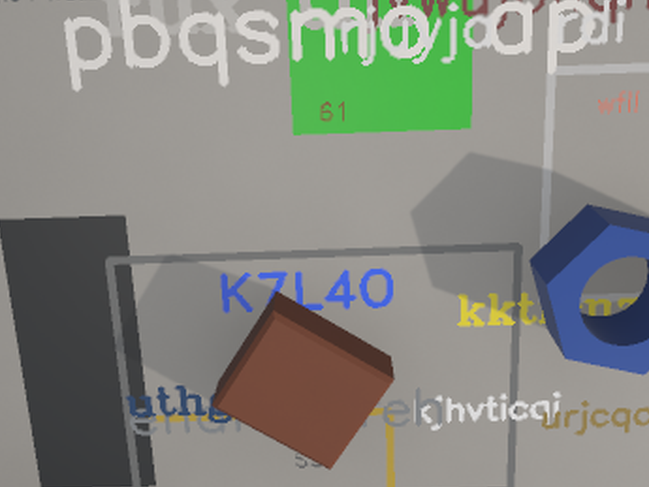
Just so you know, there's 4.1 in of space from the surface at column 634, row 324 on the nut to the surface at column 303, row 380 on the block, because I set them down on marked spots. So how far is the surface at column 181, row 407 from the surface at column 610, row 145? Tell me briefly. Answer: 6.4 in
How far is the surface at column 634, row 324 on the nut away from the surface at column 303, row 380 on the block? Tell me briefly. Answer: I'll go with the given 4.1 in.
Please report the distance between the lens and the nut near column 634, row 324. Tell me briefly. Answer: The depth is 10.2 in.
